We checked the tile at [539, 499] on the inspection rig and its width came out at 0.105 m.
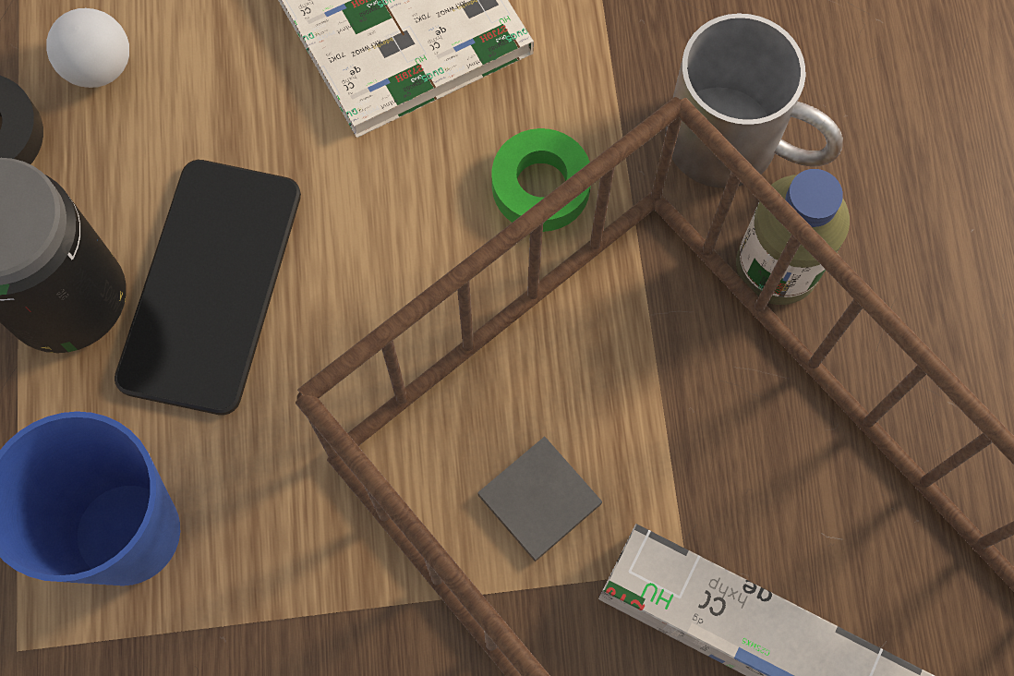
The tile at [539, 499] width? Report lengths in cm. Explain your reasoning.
Actual size ≈ 10.5 cm, as given
So the width is 10.5 cm.
